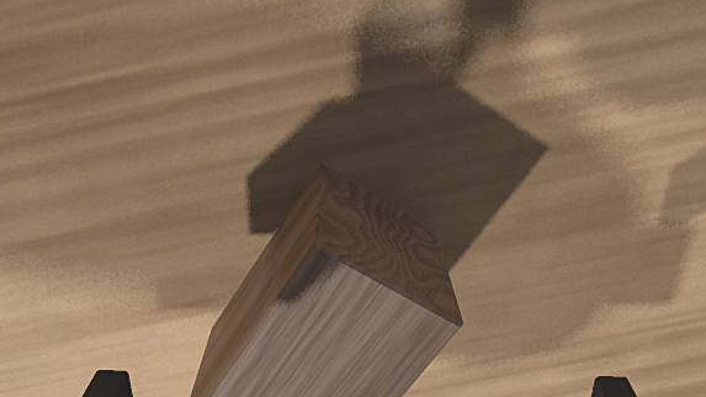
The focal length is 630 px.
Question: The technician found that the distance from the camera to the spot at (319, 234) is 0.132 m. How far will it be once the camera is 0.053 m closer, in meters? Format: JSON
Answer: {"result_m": 0.079}

